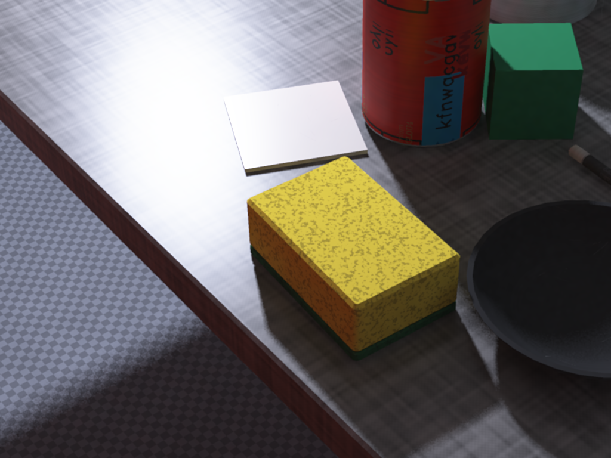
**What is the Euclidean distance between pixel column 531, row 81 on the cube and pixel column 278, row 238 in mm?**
~192 millimeters

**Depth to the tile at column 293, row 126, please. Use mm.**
~767 millimeters

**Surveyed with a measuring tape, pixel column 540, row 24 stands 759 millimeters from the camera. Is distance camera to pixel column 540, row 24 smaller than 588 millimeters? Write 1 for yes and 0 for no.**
0

